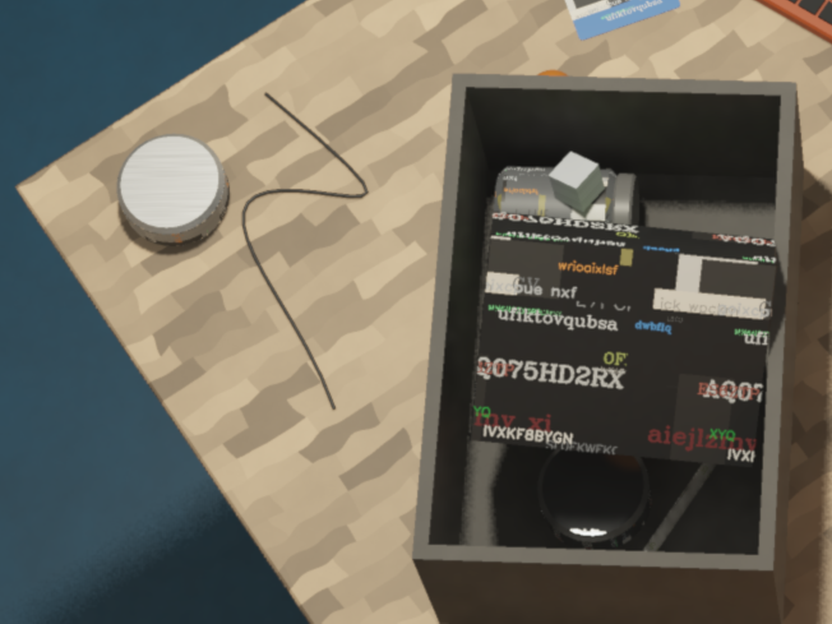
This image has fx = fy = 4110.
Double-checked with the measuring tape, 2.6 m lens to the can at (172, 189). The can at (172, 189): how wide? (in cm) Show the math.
Depth = 260.0 cm (as stated)
Endpoints: (124, 214), (221, 165)
Size in pixels = √((221 - 124)² + (214 - 165)²) = 109 px
Actual size = depth · size in pixels / focal length = 260.0 · 109 / 4110 = 6.9 cm
